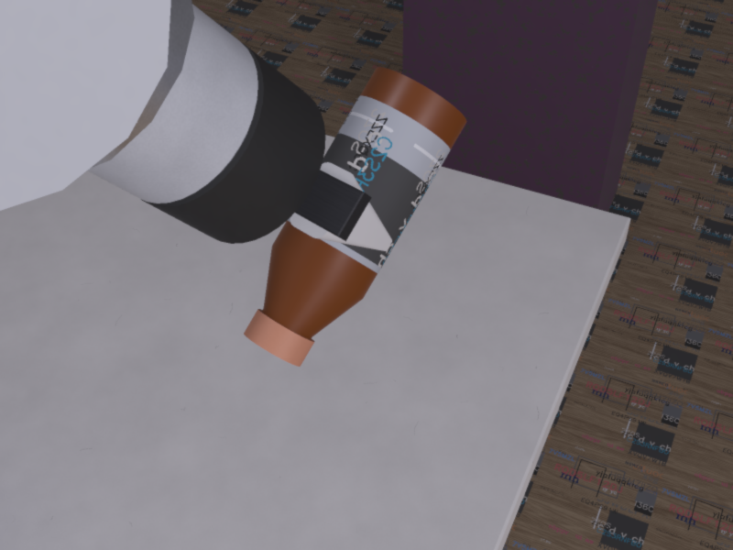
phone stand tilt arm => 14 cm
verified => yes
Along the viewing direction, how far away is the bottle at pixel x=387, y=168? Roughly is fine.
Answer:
I'd say 44 cm.
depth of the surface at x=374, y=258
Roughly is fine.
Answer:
That's 45 cm.
